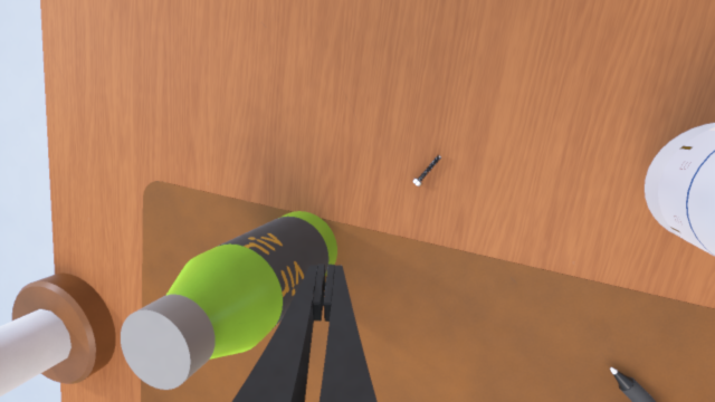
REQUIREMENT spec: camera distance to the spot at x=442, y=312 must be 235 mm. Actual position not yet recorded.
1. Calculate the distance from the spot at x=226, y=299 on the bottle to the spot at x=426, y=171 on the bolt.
121 mm
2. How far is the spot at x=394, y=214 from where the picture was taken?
224 mm
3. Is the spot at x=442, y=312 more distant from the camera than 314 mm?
no
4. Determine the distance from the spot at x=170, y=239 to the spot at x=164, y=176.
46 mm
